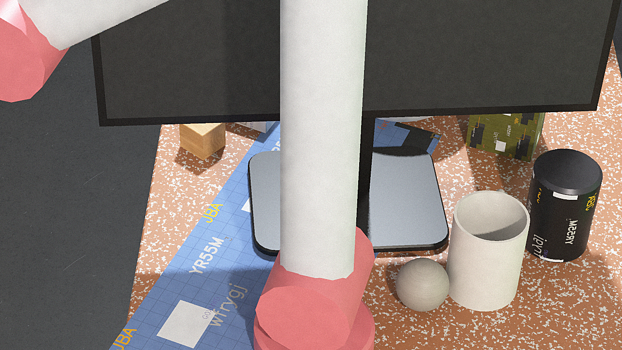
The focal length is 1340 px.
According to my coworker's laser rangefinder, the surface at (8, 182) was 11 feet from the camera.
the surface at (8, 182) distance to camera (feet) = 11
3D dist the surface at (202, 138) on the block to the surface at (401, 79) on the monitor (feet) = 1
